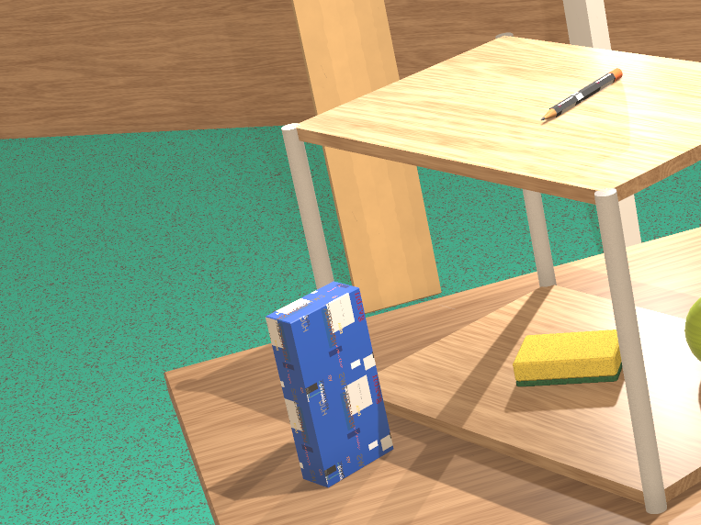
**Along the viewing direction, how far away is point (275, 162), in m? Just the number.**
5.75

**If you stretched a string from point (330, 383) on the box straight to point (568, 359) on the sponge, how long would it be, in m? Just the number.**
0.25

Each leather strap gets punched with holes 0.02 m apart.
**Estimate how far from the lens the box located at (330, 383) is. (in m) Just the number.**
2

